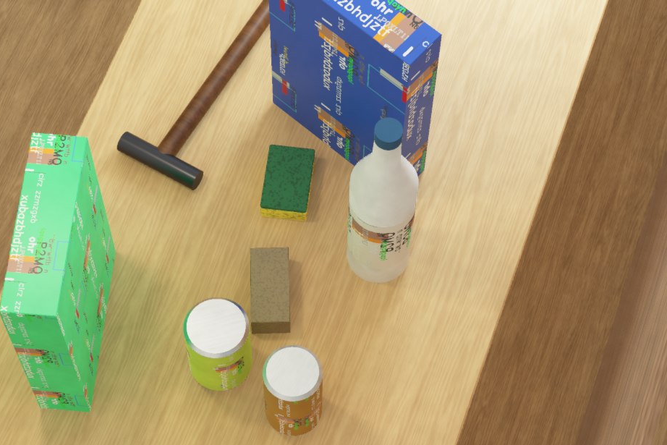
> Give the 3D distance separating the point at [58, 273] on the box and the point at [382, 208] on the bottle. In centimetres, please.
Around 37 cm.
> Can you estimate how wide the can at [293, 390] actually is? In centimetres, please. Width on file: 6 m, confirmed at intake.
That 6 m doesn't fit this picture. I'd estimate 6 cm.
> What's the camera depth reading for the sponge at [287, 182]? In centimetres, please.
Somewhere near 200 cm.
